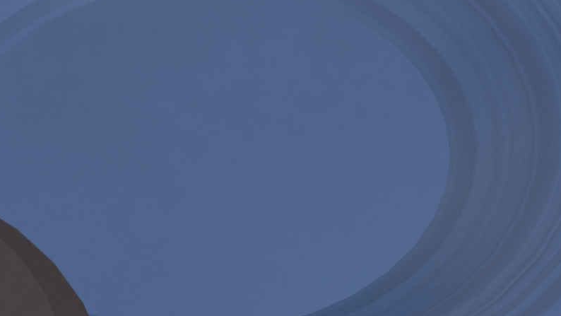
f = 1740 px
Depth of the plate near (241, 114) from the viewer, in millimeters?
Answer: 346
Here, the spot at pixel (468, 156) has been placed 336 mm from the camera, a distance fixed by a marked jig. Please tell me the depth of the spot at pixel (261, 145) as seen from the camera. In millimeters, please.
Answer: 339
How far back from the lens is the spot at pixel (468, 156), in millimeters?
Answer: 336
